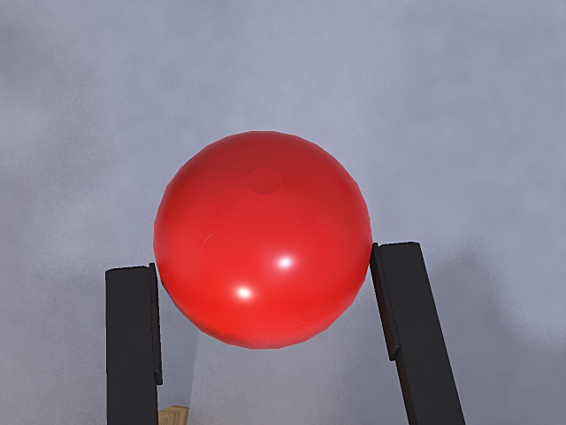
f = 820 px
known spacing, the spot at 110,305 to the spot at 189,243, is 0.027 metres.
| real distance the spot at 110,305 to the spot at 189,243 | 0.027 metres. |
